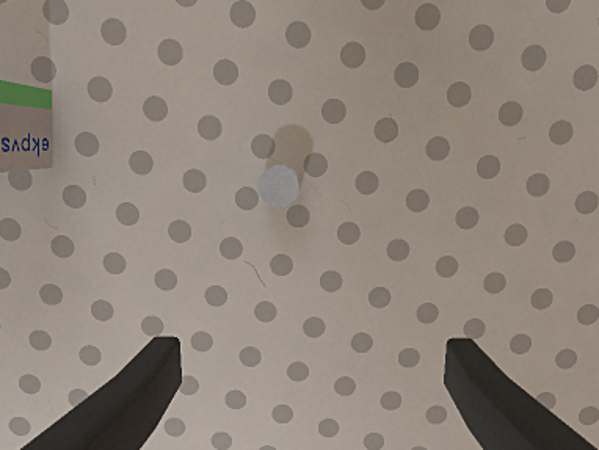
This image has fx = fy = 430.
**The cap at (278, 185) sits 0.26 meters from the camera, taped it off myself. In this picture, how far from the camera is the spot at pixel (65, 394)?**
~0.311 meters

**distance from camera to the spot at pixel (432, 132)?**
~0.265 meters

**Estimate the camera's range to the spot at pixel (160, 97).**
~0.27 meters

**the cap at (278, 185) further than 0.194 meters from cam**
yes

